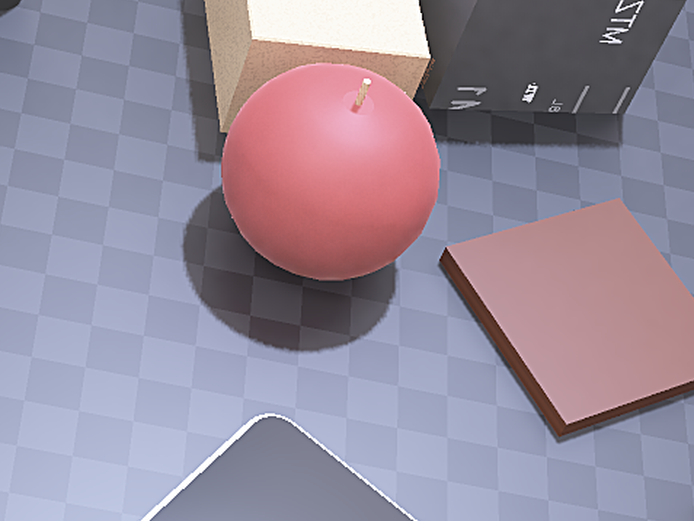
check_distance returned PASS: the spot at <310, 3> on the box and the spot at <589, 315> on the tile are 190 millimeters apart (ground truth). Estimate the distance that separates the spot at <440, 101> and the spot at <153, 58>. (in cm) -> 14.1
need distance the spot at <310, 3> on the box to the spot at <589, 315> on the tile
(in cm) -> 19
